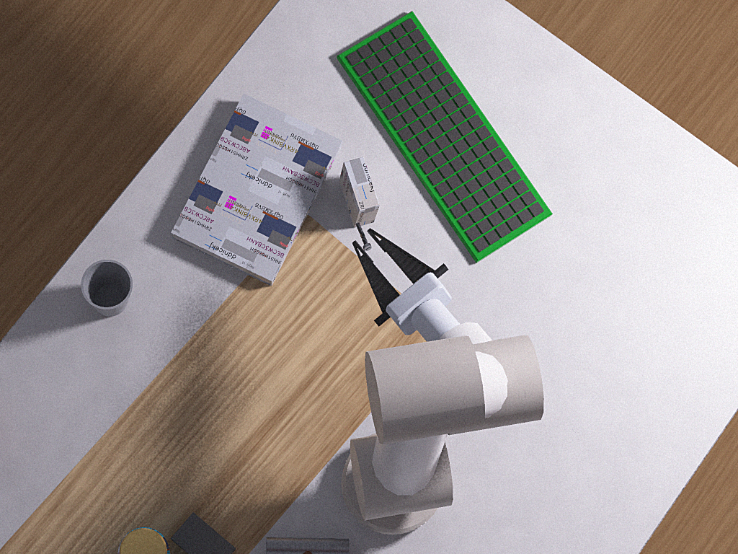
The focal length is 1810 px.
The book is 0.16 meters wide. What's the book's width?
0.16 meters
